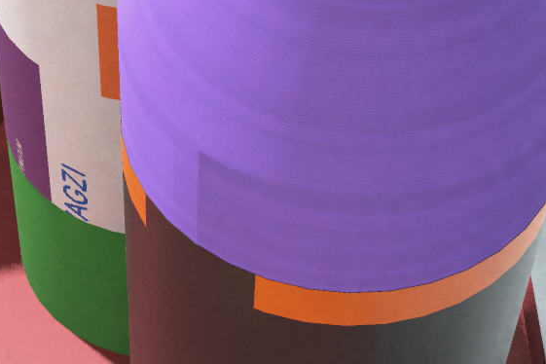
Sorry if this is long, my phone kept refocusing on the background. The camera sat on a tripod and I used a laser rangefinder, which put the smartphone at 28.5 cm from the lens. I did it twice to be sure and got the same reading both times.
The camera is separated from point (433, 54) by 19.2 cm.
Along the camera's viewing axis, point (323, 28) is 19 cm out.
